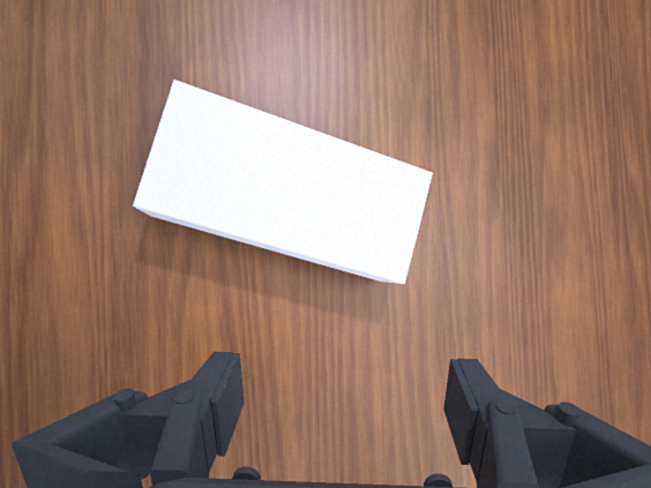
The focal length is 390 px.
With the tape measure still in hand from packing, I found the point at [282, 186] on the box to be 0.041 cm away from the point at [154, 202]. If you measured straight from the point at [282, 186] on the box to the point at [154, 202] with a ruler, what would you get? I think there's been a mix-up: it looks like 6.5 cm, not 0.041 cm.
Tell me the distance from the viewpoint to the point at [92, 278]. I'd estimate 22.5 cm.
